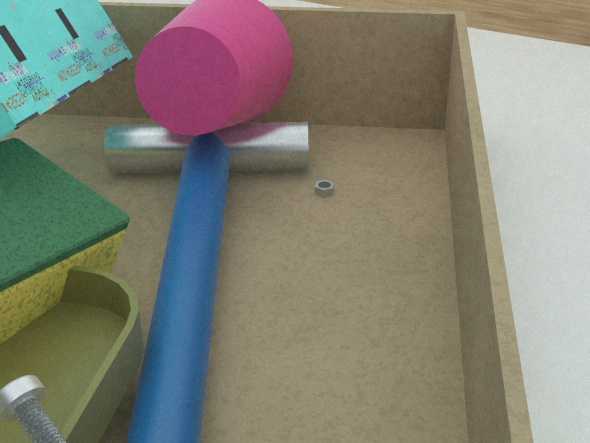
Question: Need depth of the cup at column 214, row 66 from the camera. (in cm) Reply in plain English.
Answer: Roughly 41.2cm.

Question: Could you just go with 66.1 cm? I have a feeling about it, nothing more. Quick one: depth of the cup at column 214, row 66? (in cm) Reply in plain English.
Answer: 41.2cm.

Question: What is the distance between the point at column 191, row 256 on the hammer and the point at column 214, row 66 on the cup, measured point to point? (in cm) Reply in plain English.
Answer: Estimated: 9.8cm.

